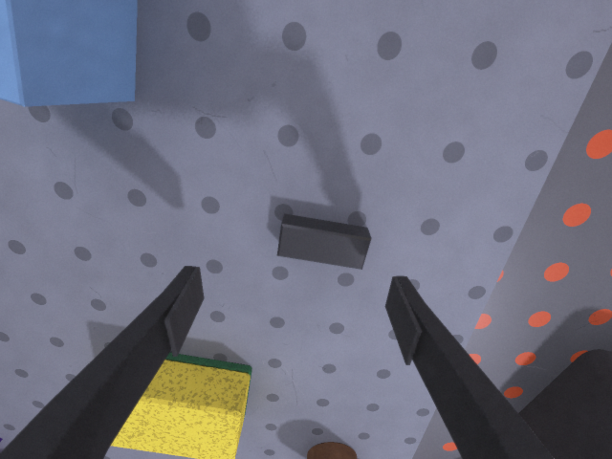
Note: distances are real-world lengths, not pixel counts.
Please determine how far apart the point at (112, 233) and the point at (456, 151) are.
20.3cm

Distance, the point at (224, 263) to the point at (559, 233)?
20.2cm

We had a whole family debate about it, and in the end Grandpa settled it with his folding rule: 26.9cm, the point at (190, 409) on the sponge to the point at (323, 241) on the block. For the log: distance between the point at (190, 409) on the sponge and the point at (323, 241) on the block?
26.9cm

